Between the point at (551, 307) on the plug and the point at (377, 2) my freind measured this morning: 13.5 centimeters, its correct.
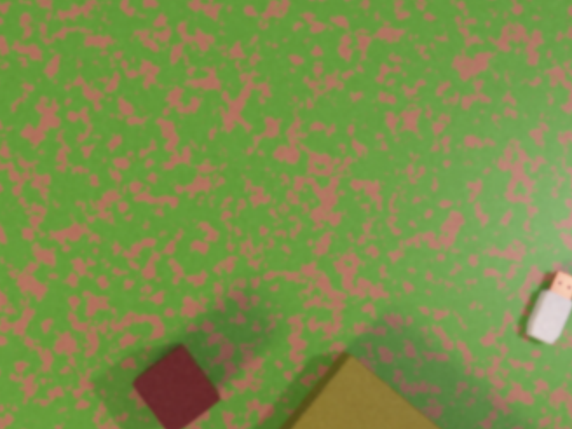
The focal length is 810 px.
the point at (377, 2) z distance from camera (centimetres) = 32.6
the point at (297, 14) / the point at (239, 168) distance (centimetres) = 6.4
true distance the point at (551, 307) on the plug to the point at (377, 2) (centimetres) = 13.5
